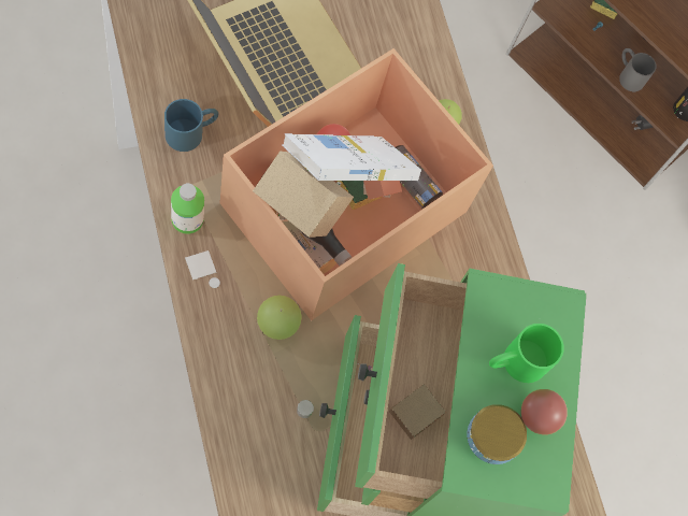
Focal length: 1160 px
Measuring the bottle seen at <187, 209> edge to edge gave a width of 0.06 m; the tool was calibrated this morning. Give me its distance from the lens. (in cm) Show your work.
Physical size = 6.0 cm, as given
Opposite edges: (171, 209), (203, 209)
Size in pixels = 203 - 171 = 32 px
Depth = focal length * physical size / size in pixels = 1160 * 6.0 / 32 = 217.5 cm
